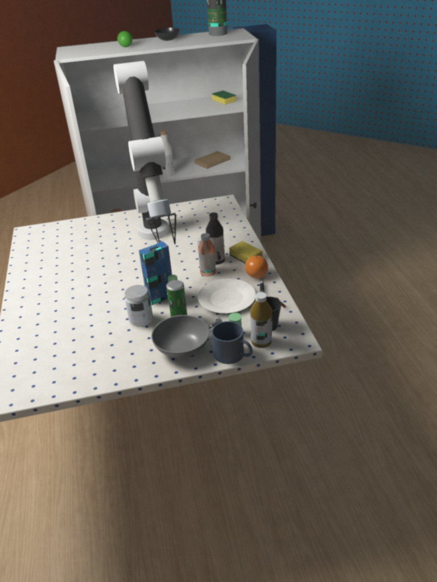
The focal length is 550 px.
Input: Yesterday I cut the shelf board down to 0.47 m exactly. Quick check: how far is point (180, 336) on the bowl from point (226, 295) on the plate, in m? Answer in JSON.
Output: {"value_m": 0.24}
